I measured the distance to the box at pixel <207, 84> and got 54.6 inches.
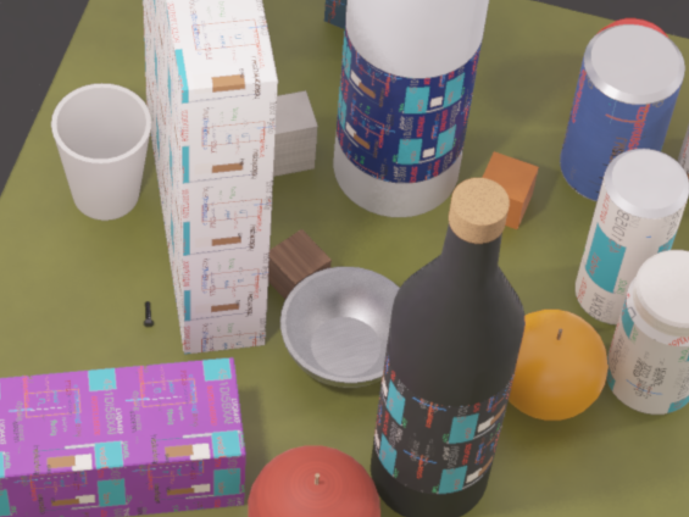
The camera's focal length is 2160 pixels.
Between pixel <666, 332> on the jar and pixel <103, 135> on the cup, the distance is 18.8 inches.
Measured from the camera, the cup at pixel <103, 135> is 67.8 inches away.
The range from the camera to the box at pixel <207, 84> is 54.6 inches.
